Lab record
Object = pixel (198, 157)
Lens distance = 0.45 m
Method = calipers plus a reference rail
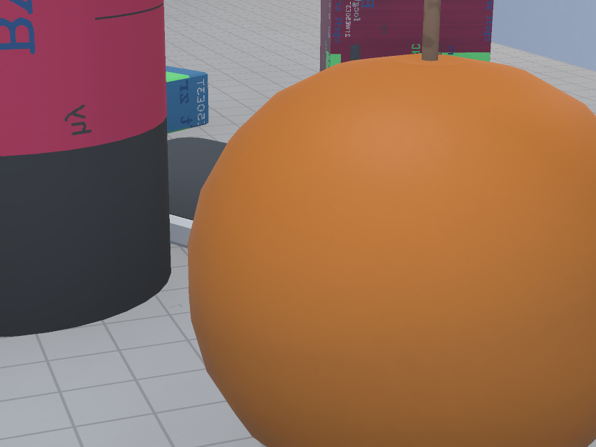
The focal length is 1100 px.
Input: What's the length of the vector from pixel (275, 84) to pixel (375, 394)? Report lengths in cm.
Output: It comes to 48.6 centimeters.
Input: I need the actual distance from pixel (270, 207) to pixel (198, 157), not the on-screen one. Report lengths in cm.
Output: It comes to 26 centimeters.
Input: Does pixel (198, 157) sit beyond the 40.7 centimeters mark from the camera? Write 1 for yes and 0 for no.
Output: 1
